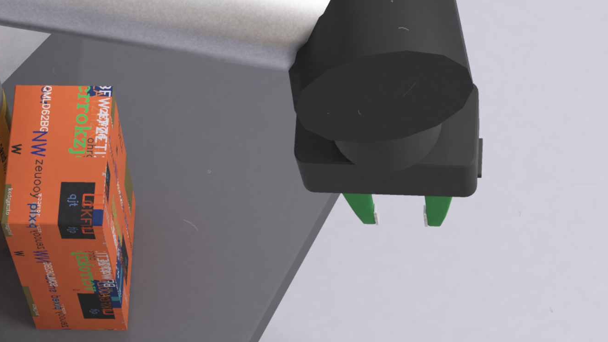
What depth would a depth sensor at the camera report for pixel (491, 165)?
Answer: 212 cm, roughly.
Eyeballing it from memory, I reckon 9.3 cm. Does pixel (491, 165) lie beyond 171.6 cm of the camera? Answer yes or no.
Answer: yes
